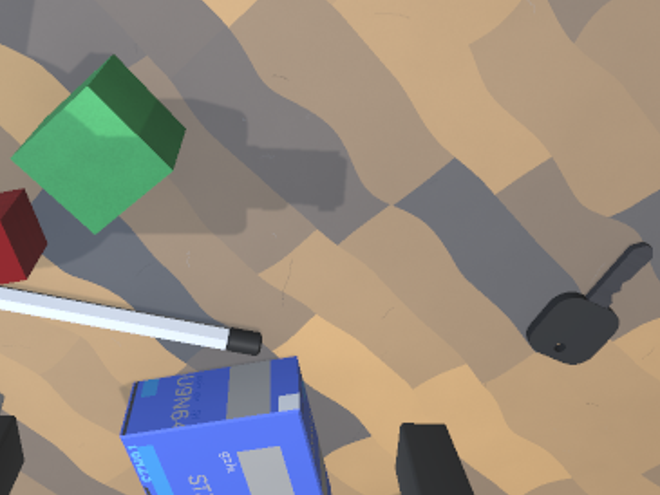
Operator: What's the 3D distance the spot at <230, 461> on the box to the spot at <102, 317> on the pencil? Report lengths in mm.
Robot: 68 mm
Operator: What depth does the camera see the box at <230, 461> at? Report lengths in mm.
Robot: 230 mm
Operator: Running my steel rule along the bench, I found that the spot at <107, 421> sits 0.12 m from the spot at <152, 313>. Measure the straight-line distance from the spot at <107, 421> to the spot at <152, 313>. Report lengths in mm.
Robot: 120 mm
